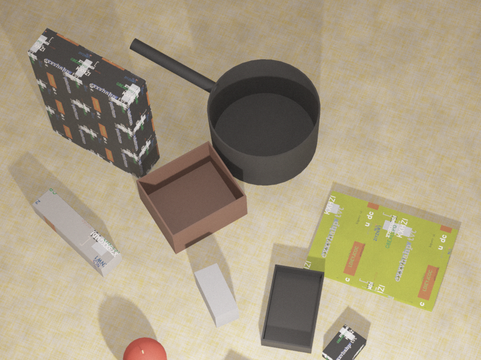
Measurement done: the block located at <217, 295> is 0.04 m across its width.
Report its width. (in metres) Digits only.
0.04
